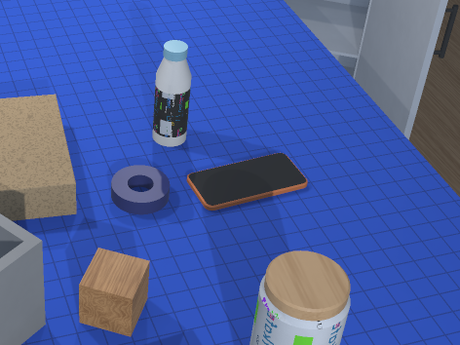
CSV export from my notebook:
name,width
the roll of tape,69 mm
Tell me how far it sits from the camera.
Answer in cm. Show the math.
Actual size ≈ 6.9 cm, as given
Edge pixels: (111, 189), (169, 189)
Size in pixels = 169 - 111 = 58 px
Focal length ≈ 890 px
Depth = focal length · actual size / size in pixels = 890 · 6.9 / 58 = 105.9 cm
